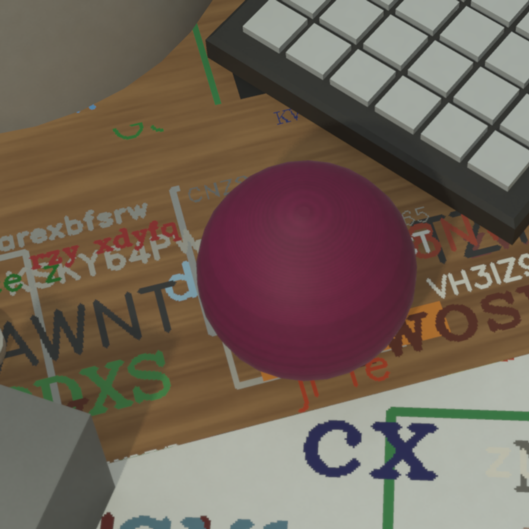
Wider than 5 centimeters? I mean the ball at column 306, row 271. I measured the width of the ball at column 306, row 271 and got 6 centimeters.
Yes
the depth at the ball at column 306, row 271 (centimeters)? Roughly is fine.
About 41 centimeters
